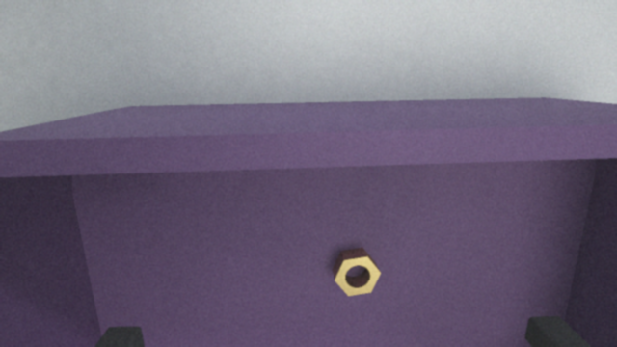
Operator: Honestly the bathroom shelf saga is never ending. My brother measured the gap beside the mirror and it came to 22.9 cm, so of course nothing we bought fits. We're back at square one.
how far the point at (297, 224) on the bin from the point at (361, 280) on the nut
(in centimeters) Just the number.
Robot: 4.3
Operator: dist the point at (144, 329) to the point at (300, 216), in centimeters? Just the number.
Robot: 9.9
